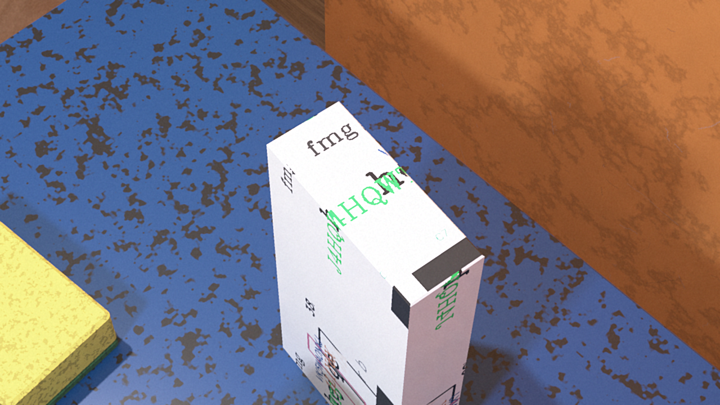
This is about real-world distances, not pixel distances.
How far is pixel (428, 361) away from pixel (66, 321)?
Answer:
206 millimeters
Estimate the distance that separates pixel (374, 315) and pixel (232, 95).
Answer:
279 millimeters
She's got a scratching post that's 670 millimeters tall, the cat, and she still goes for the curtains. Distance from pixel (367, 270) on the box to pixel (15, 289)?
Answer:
236 millimeters
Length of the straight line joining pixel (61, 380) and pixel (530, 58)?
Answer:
406 millimeters
